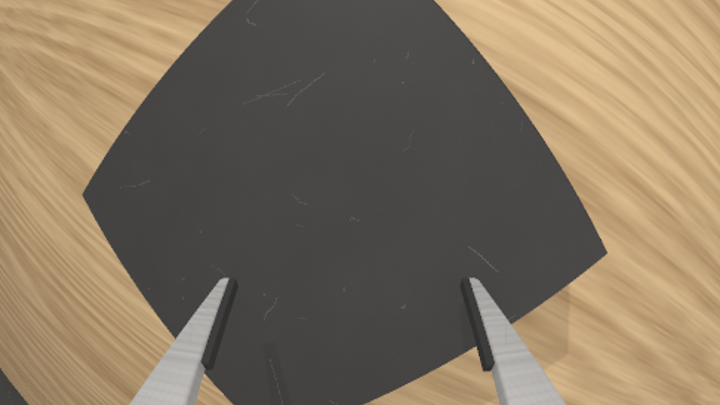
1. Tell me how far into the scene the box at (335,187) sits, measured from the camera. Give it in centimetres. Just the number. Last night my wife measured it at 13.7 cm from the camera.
13.7
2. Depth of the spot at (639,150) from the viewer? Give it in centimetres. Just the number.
15.5
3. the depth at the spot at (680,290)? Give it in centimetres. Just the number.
16.1
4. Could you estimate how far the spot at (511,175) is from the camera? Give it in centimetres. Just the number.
12.5
